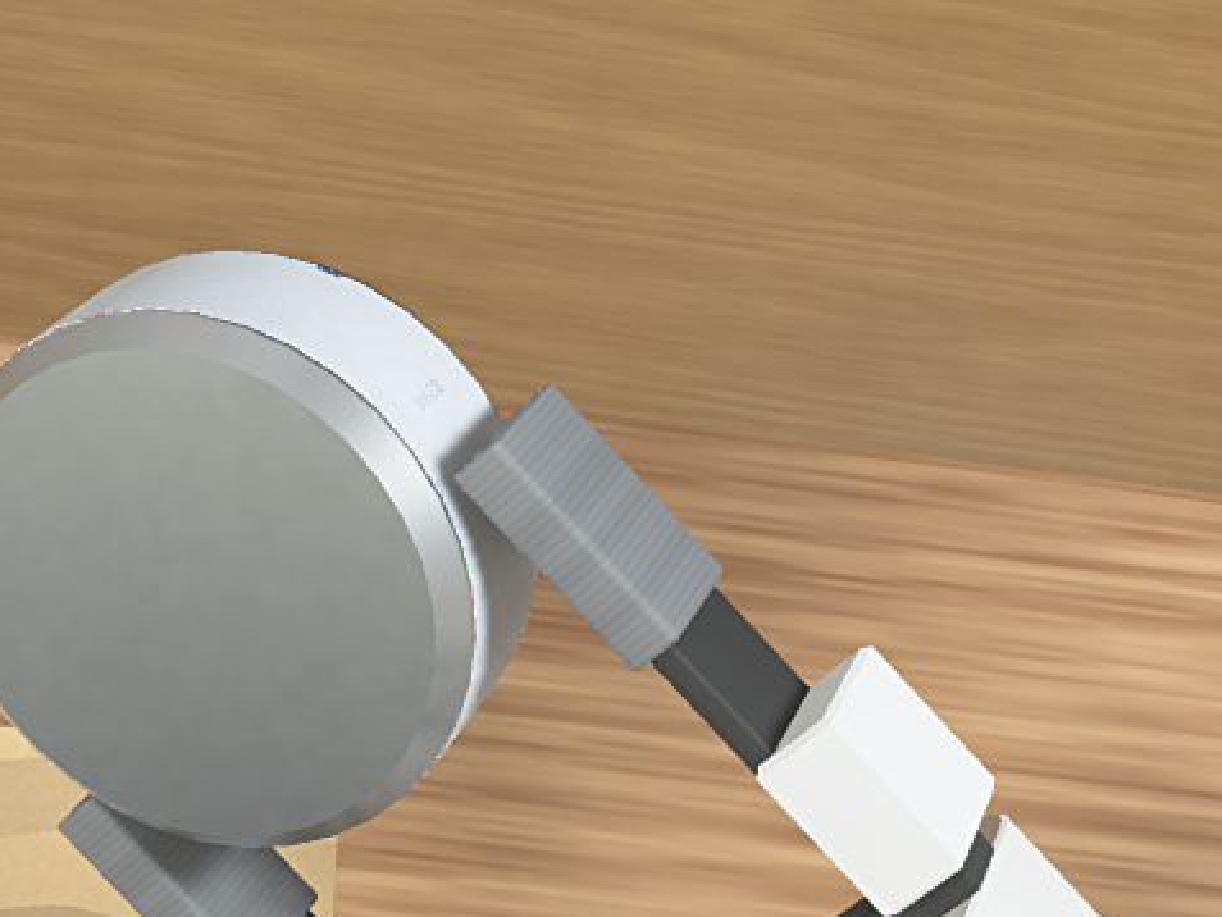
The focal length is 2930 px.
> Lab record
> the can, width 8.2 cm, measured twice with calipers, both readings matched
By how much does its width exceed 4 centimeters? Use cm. 4.2
